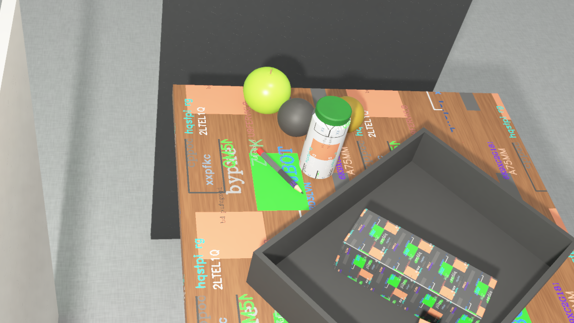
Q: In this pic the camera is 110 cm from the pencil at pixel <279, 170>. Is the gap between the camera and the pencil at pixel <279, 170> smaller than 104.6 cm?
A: nope
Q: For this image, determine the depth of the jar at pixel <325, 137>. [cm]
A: 103.9 cm from the camera.
